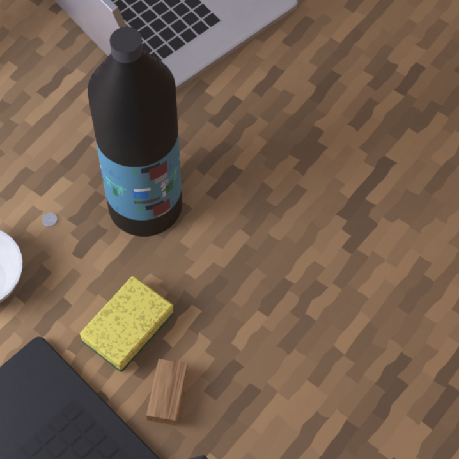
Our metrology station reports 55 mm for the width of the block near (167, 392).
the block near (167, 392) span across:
55 mm.
